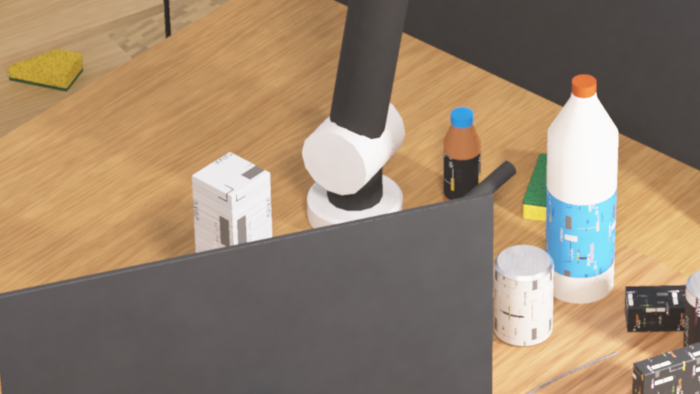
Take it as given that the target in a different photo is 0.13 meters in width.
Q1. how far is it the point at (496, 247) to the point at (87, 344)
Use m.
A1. 0.9

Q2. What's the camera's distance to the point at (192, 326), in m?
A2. 3.9

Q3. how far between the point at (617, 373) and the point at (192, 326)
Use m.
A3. 0.8

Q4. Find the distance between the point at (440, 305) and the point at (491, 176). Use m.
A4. 0.6

